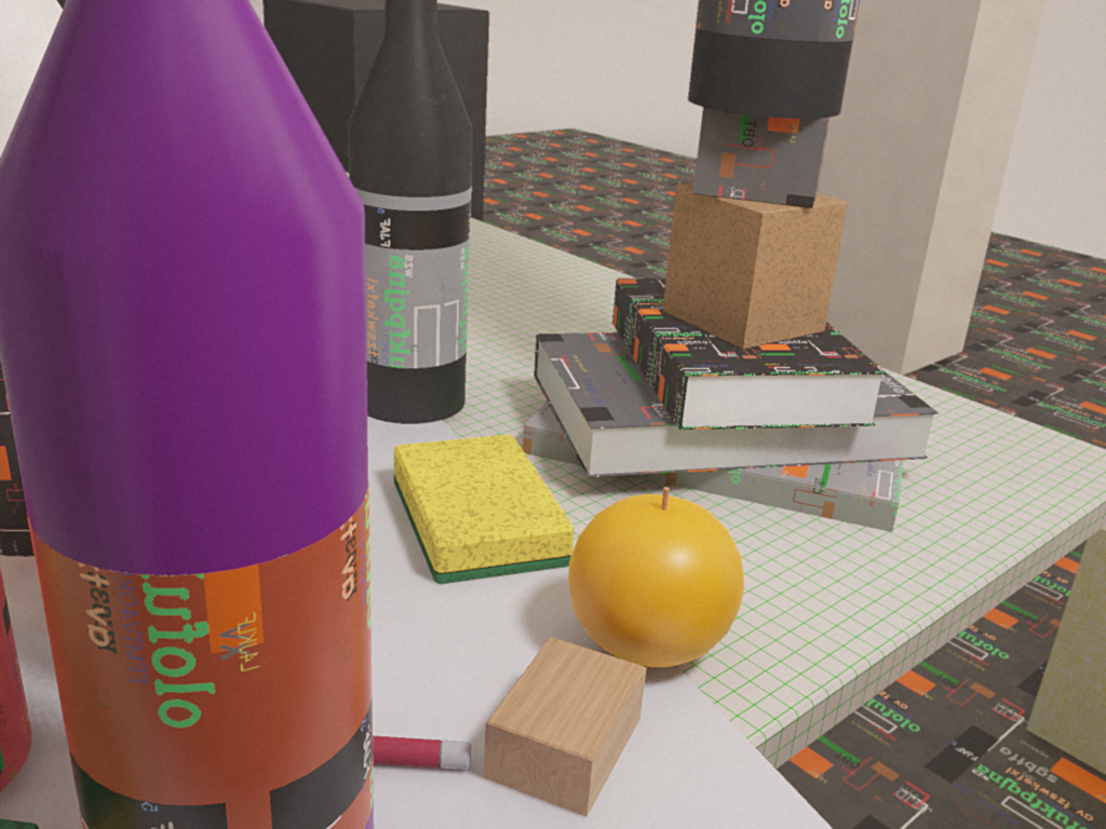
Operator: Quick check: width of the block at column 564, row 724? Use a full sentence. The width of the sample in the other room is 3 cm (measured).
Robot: The block at column 564, row 724 has a width of 5.3 cm.
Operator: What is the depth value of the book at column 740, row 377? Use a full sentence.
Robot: The camera sees the book at column 740, row 377 at a depth of 58.2 cm.
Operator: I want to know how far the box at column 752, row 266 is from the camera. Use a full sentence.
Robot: The camera sees the box at column 752, row 266 at a depth of 59.4 cm.
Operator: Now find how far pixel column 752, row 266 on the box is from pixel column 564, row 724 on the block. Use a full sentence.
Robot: The 3D distance between pixel column 564, row 724 on the block and pixel column 752, row 266 on the box comes to 30.6 cm.
